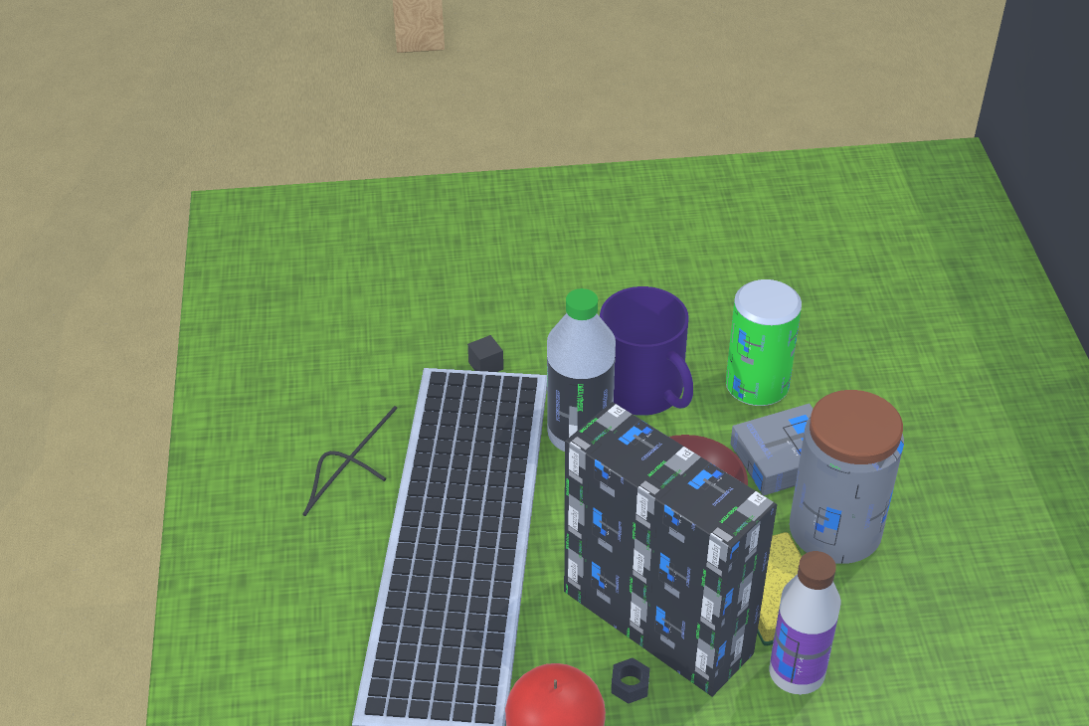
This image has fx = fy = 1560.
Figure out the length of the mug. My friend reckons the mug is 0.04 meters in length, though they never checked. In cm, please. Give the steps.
Depth ≈ 159.7 cm
Edge pixels: (639, 287), (659, 411)
Span in the image = √((659 − 639)² + (411 − 287)²) = 126 px
Actual span = depth × span in the image ÷ focal length = 159.7 × 126 ÷ 1560 = 12.9 cm
